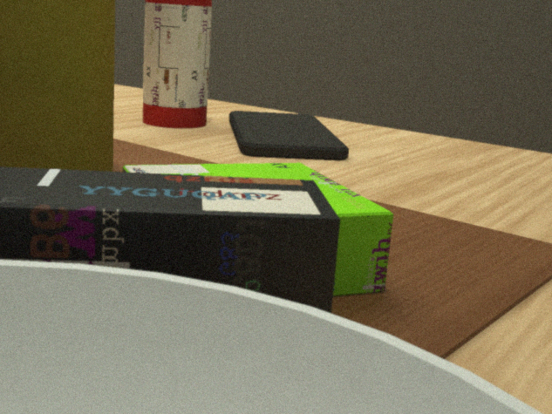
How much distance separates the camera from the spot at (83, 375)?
13.9 cm.
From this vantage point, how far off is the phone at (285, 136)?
49.5 cm.
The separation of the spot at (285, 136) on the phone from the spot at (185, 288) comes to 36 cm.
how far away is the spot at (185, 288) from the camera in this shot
14.4 cm.
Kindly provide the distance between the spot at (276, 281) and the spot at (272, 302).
4.5 cm.
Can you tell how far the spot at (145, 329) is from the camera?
14.3 cm.
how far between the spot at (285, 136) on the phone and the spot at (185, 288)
36 cm.
